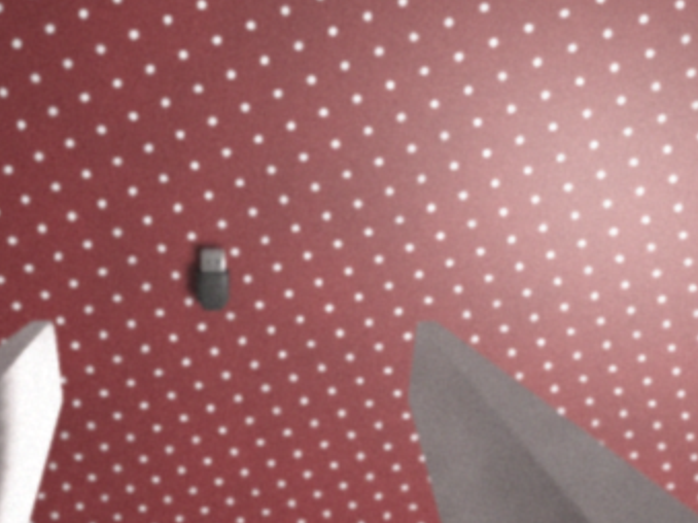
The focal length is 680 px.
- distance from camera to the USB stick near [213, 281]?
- roughly 366 mm
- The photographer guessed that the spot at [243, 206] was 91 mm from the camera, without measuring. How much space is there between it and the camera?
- roughly 361 mm
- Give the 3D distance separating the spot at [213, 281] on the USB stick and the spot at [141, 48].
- roughly 127 mm
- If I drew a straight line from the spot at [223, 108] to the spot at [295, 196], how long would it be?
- roughly 61 mm
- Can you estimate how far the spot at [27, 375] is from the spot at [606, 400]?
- roughly 414 mm
